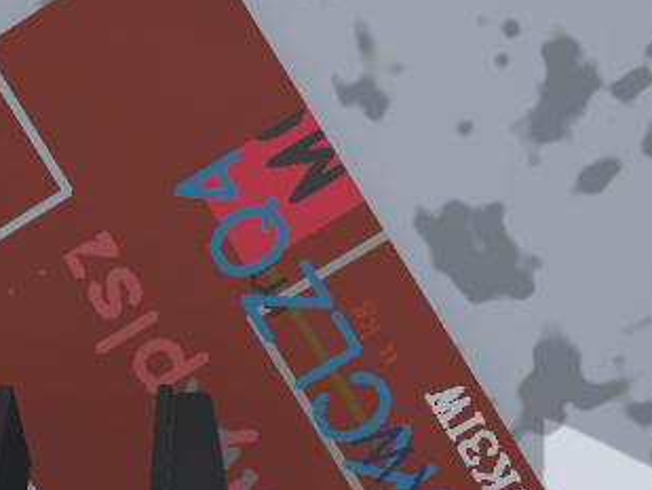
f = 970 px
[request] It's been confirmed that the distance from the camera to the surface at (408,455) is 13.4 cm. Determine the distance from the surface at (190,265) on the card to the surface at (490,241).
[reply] I get 4 cm.
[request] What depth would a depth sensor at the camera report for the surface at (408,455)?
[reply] From what you told me, 13.4 cm.
